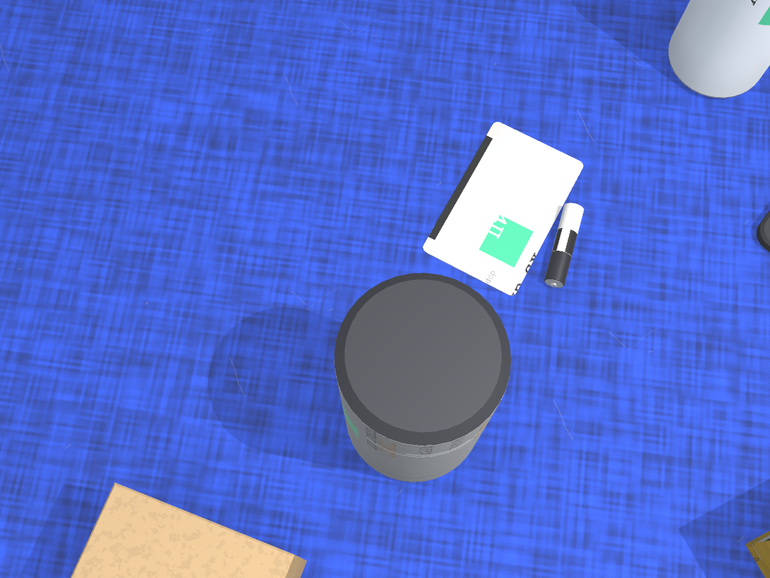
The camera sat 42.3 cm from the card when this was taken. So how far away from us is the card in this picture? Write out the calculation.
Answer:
Depth = 42.3 cm (your figure)
So the depth is 42.3 cm.
